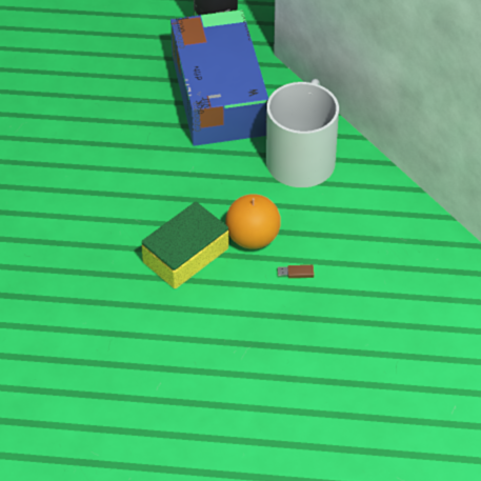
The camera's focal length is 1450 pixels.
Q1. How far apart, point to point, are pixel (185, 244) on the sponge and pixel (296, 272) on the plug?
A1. around 0.13 metres

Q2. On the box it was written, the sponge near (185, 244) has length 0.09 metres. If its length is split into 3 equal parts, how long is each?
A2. 0.03 metres

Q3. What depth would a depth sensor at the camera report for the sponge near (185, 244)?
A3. around 1.58 metres

